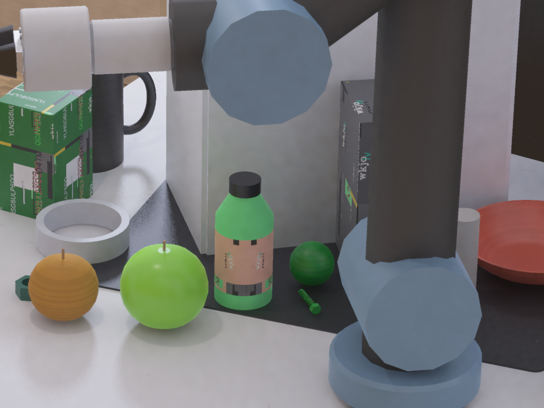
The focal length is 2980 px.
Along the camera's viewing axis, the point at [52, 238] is 2.87 m out.
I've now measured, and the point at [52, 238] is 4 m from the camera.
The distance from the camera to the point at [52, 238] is 4 m.
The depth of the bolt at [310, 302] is 3.9 m.
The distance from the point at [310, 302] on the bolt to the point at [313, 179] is 0.2 m.
